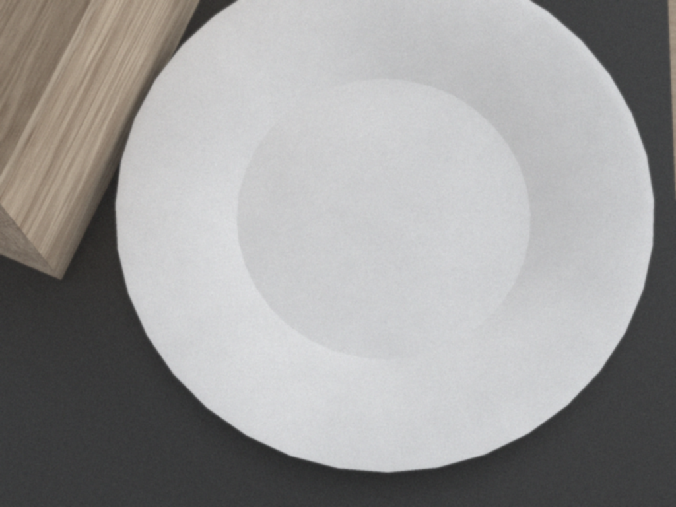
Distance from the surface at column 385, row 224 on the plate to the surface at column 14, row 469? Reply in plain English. Looks like 134 millimeters.
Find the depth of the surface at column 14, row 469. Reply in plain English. I'd say 419 millimeters.
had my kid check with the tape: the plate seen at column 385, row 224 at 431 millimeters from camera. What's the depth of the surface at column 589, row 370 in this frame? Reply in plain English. The depth is 405 millimeters.
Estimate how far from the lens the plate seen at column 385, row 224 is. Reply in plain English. That's given as 431 millimeters.
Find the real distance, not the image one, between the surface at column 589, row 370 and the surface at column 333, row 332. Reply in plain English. I get 77 millimeters.
